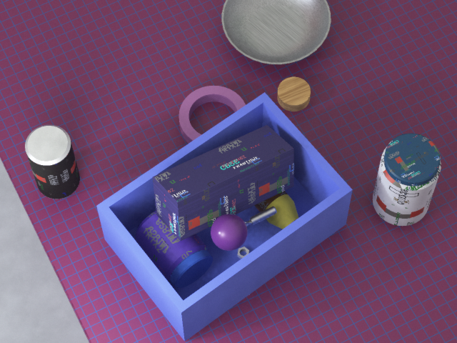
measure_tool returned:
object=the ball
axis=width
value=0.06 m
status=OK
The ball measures 0.06 m across.
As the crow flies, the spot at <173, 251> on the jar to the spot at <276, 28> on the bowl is 0.55 m.
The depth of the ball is 2.07 m.
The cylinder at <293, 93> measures 0.06 m across.
